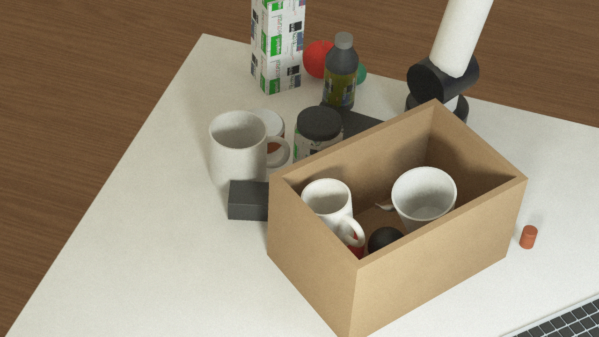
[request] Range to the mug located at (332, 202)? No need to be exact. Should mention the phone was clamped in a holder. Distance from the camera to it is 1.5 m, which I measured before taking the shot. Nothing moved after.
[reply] 1.5 m
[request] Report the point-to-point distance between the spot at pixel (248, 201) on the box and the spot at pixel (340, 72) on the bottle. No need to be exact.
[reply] 0.3 m
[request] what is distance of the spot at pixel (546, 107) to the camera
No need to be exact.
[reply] 2.9 m
